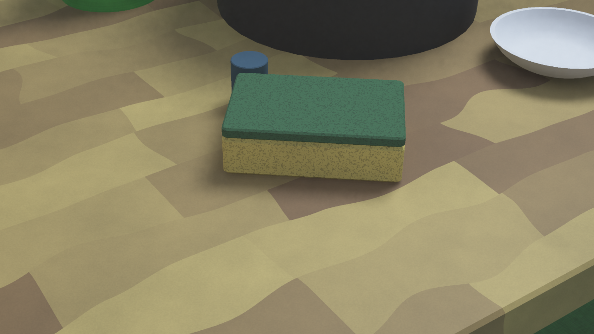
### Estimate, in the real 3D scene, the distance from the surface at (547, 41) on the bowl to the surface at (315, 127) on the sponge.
22.5 centimeters

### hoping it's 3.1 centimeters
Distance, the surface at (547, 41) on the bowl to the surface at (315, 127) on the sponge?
22.5 centimeters

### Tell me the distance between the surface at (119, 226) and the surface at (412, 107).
19.6 centimeters

